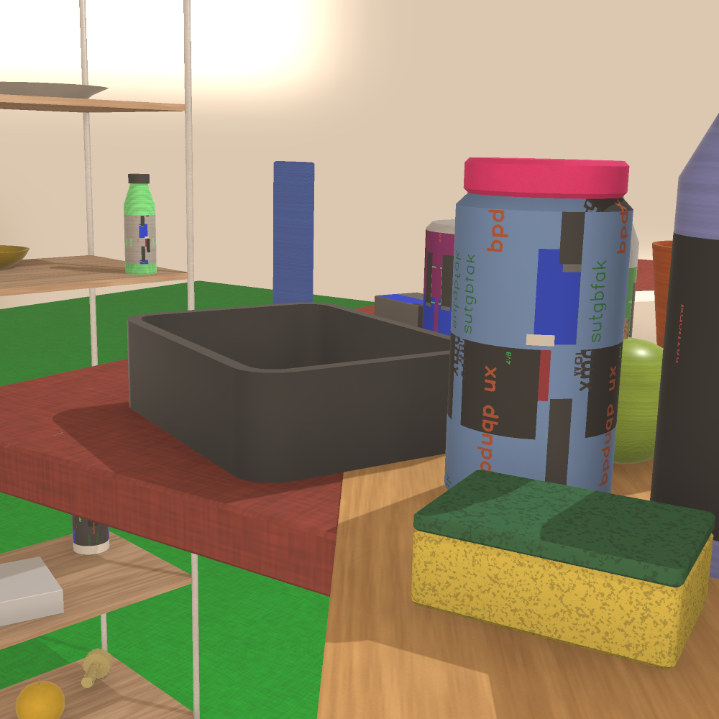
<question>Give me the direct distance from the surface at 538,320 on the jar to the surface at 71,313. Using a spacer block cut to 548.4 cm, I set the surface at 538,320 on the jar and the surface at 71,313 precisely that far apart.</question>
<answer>548.4 cm</answer>
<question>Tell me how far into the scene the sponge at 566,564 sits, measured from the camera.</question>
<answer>~33.2 cm</answer>
